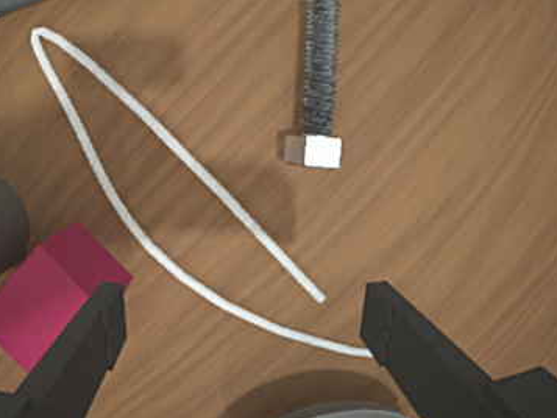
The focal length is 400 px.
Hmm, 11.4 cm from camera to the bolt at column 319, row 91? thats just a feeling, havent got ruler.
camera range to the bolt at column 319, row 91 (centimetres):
21
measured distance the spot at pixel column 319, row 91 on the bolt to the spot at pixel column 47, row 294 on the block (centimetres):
18
